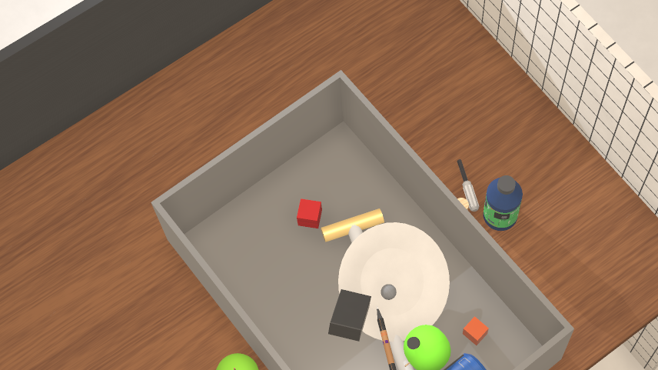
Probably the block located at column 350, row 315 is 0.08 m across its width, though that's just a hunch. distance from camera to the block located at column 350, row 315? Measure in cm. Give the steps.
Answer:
True size ~ 5.2 cm
Endpoints: (334, 310), (365, 319)
Size in the image = sqrt((365 - 334)**2 + (319 - 310)**2) = 32 px
Focal length ~ 1260 px
Distance = focal length * true size / size in the image = 1260 * 5.2 / 32 = 204.8 cm
